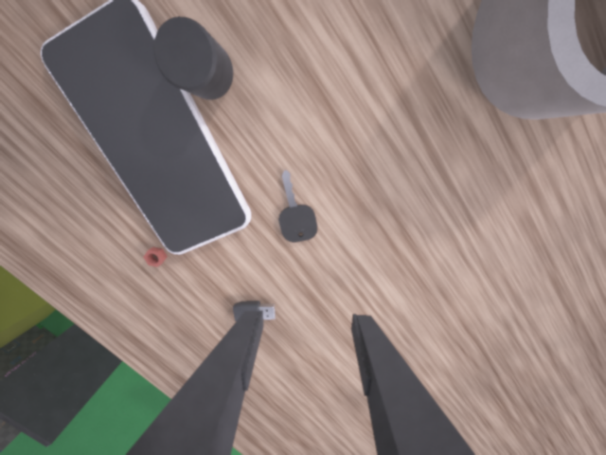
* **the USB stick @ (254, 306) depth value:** 19.3 cm
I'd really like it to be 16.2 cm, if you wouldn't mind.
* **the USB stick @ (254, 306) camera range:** 19.3 cm
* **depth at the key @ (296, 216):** 17.3 cm
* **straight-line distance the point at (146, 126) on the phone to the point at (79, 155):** 5.9 cm
